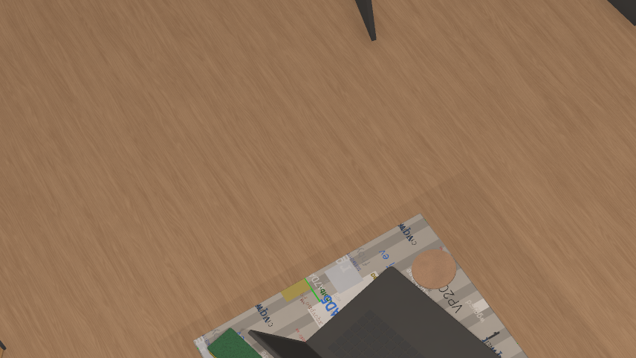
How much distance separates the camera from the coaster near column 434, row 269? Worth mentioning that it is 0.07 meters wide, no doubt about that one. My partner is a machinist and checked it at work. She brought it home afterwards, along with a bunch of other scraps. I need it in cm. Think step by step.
Physical span ≈ 7.0 cm (from the question)
Edges: (411, 269), (455, 269)
Apparent span = 455 - 411 = 44 px
Focal length ≈ 1260 px
Distance from the camera = focal length · physical span / apparent span = 1260 · 7.0 / 44 = 200.5 cm
